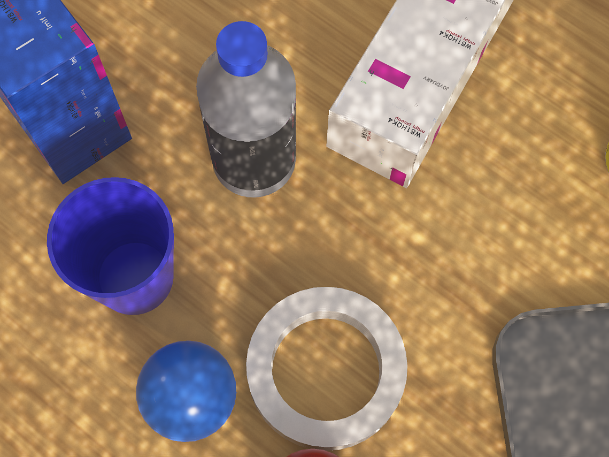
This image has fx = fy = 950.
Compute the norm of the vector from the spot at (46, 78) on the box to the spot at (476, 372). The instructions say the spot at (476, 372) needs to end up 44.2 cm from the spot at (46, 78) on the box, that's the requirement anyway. 35.3 cm
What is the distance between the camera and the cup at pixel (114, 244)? 69.2 cm
